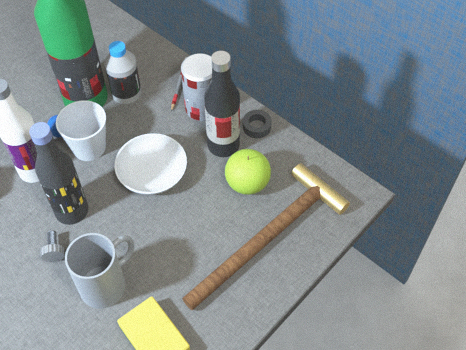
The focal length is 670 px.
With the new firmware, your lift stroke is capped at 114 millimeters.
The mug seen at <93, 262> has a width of 83 millimeters.
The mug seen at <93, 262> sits 1089 millimeters from the camera.
